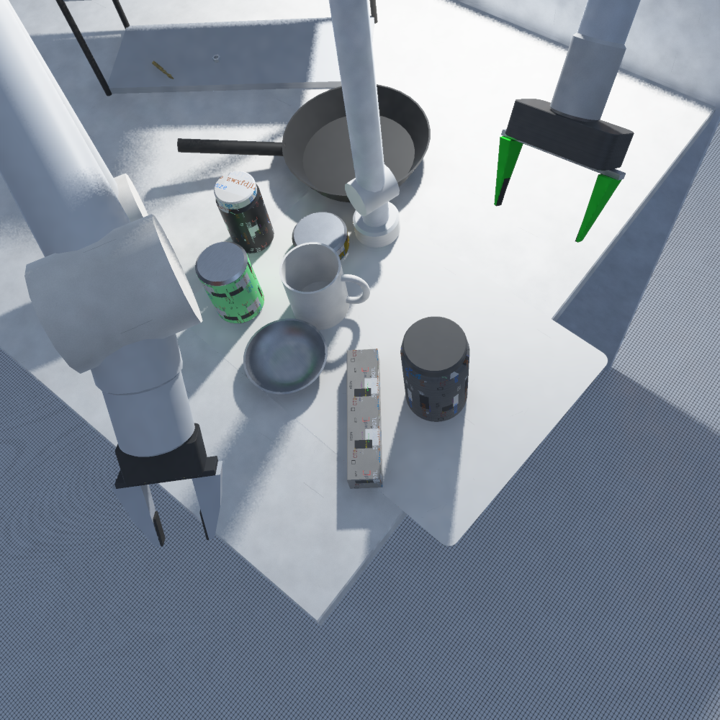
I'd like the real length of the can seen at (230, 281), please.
Roughly 12.2 centimetres.
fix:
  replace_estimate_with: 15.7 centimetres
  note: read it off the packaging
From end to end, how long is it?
I'll go with the given 15.7 centimetres.
